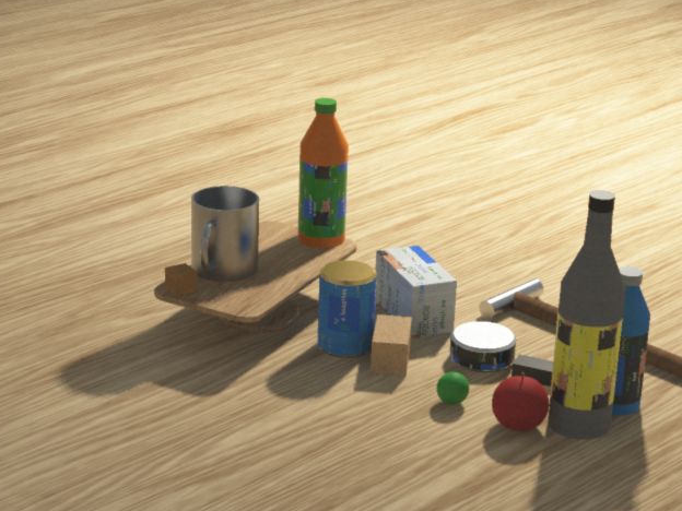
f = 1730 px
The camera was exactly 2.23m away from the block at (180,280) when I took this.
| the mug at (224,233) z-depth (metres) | 2.26 |
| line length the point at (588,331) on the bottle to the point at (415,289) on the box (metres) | 0.33 |
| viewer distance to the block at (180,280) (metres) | 2.23 |
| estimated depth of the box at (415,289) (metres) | 2.29 |
